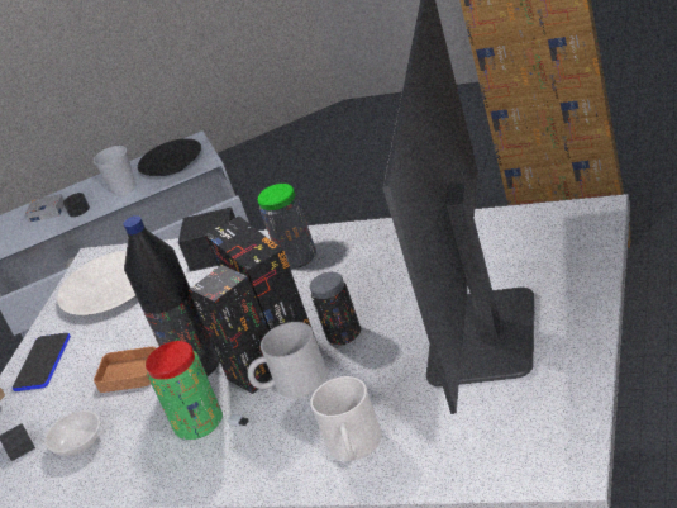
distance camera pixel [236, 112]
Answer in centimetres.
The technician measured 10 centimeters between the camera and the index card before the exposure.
Looks like 449 centimeters.

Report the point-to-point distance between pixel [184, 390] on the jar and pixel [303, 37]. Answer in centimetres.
My estimate is 270 centimeters.

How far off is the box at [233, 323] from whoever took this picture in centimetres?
That's 197 centimeters.

